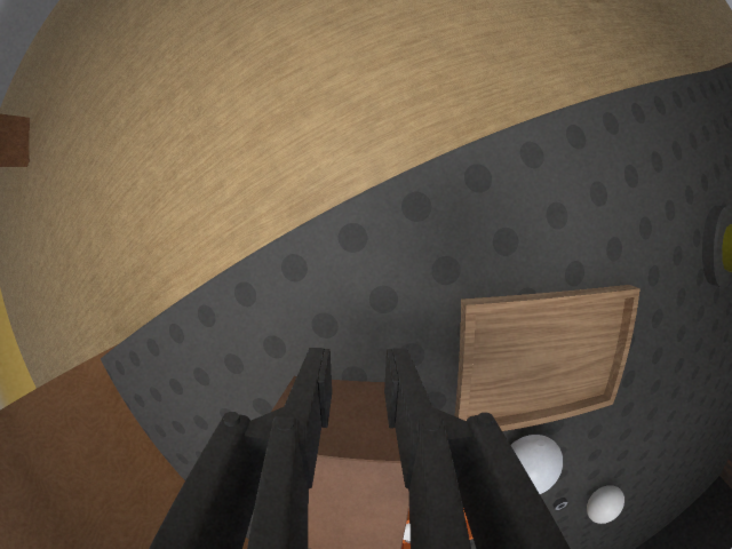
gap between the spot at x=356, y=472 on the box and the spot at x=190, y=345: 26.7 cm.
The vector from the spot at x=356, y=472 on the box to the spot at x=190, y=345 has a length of 26.7 cm.
